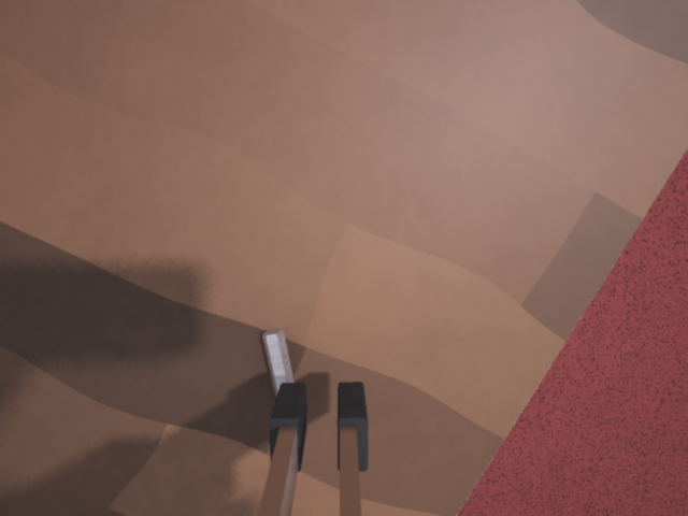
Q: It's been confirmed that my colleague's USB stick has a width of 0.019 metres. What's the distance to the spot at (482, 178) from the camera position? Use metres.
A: 0.13
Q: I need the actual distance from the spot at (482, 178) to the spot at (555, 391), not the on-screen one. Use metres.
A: 0.893
